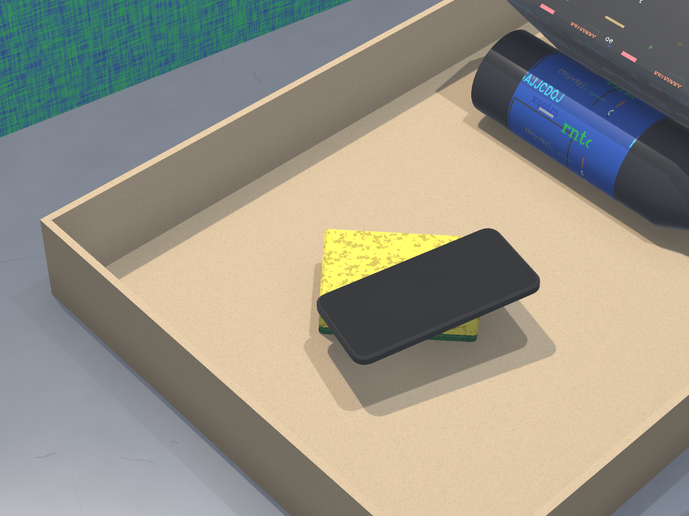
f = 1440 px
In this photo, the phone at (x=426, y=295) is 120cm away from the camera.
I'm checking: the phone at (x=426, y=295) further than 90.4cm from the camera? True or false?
True.
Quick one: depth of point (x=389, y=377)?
121.5cm.
